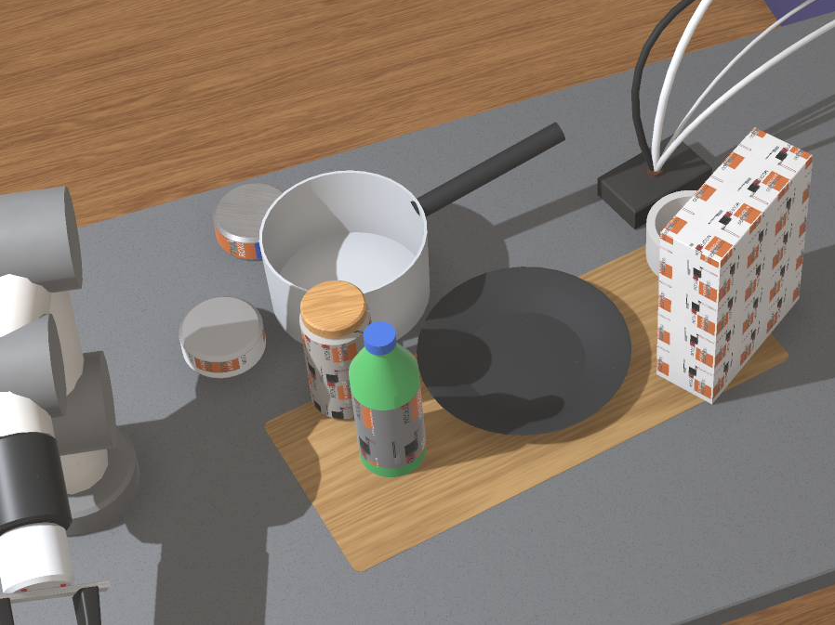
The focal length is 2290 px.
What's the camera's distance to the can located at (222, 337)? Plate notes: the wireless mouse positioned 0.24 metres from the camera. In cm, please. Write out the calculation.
Physical size ≈ 8.3 cm
Opposite edges: (181, 345), (263, 329)
Apparent size = √((263 - 181)² + (345 - 329)²) = 84 px
Depth = focal length · physical size / apparent size = 2290 · 8.3 / 84 = 226.3 cm
